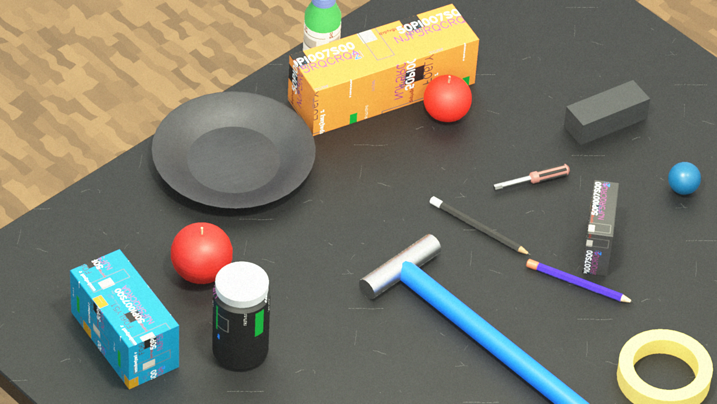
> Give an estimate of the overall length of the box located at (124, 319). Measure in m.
About 0.16 m
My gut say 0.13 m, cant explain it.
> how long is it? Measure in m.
About 0.16 m
